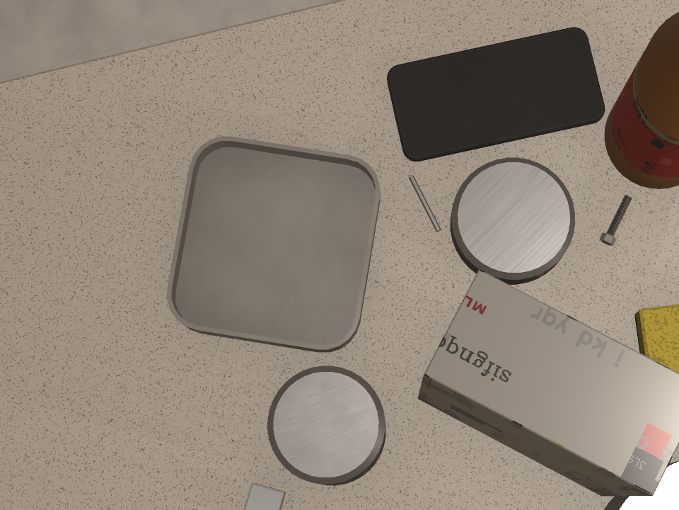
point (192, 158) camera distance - 114 cm.
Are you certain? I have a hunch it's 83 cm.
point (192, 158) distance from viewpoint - 114 cm.
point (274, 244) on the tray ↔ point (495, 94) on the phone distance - 19 cm.
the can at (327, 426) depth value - 100 cm.
